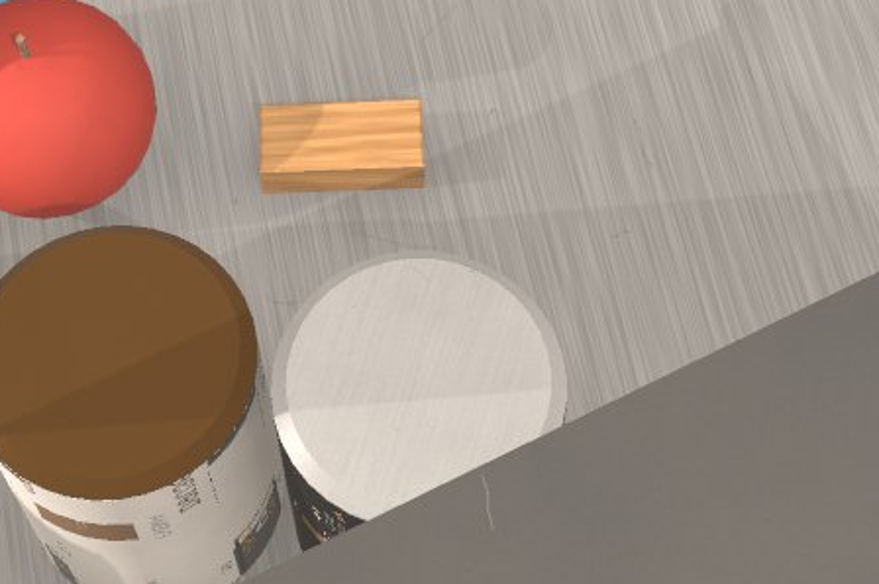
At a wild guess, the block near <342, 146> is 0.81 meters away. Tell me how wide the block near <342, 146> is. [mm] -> The block near <342, 146> has a width of 27 mm.
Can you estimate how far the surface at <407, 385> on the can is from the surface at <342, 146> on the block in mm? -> The 3D distance between the surface at <342, 146> on the block and the surface at <407, 385> on the can comes to 150 mm.
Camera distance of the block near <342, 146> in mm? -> The distance from the camera to the block near <342, 146> is 674 mm.
